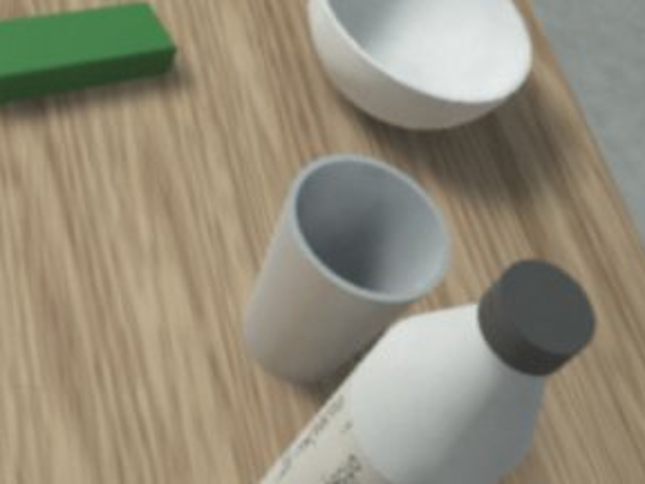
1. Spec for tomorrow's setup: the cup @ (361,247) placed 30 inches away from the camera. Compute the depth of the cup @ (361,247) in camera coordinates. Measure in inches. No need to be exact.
17
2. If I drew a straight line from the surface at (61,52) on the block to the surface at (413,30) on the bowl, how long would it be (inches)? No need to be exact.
9
